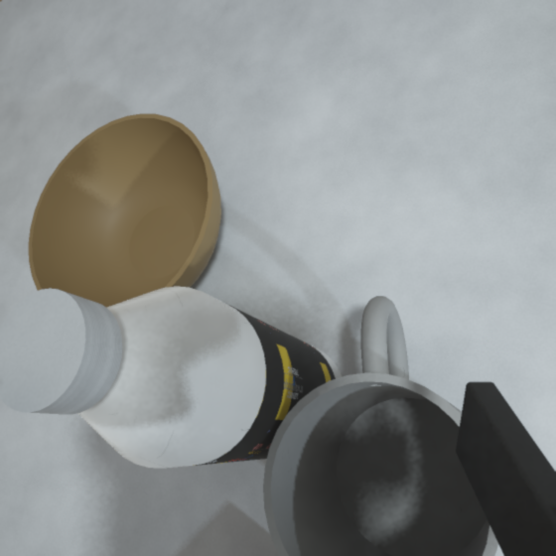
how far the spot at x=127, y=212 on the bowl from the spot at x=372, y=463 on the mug 228 mm
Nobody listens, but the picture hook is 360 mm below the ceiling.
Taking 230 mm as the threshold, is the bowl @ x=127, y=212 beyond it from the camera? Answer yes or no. yes
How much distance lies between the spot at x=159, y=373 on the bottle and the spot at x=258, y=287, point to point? 165 mm
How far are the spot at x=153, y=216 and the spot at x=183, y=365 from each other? 218 mm
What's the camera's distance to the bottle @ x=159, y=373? 138 mm
